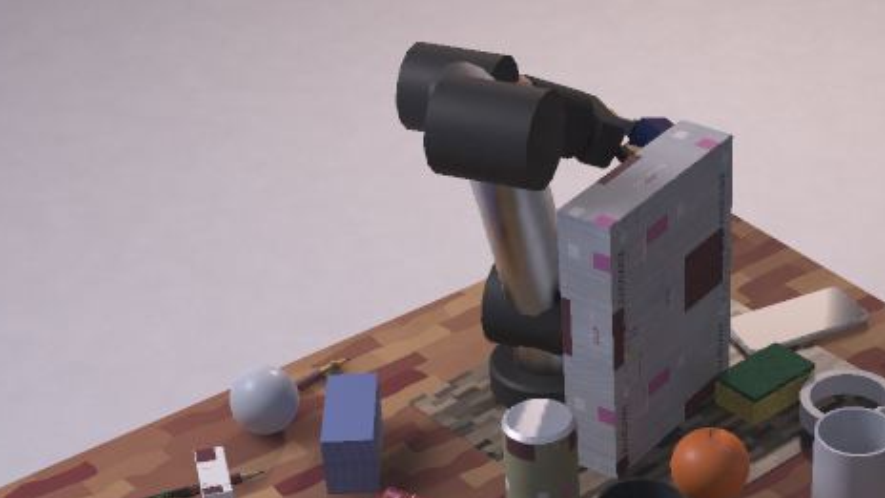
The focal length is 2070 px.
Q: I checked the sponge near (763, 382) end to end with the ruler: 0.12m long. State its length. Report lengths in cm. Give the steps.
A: Real span ≈ 12.0 cm (as stated)
No estimate is needed, so the answer is 12.0 cm.
